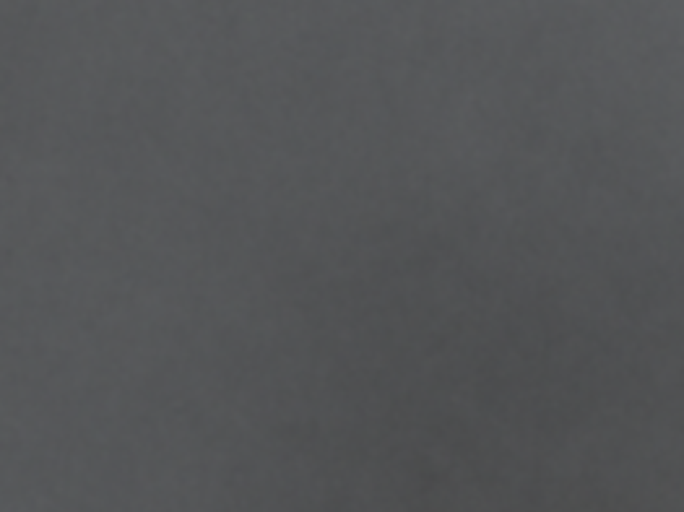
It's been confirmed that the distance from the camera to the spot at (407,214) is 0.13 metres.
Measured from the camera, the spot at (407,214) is 0.13 metres away.
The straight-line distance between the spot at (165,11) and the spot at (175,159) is 0.01 metres.
